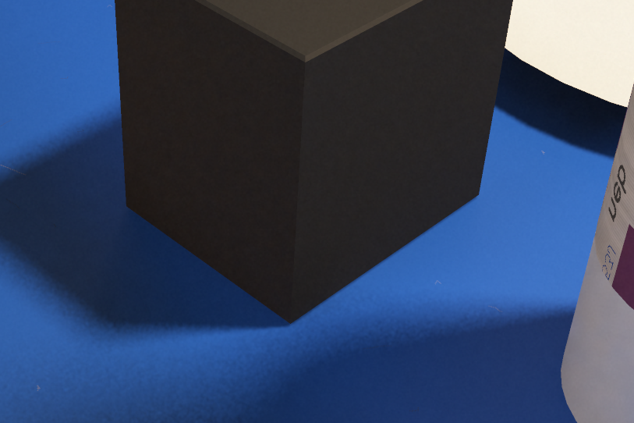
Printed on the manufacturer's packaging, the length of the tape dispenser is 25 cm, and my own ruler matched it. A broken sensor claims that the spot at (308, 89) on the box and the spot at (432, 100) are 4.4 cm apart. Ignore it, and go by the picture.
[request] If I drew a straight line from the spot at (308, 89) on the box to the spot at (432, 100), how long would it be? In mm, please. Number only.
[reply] 49
